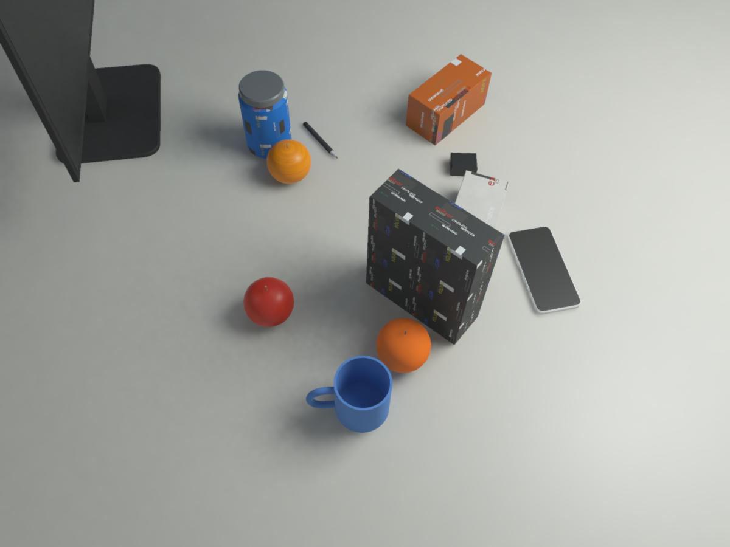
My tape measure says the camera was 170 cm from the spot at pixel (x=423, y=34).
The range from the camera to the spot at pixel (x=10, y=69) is 161 cm.
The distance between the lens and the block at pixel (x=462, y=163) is 145 cm.
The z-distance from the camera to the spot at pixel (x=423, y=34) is 170 cm.
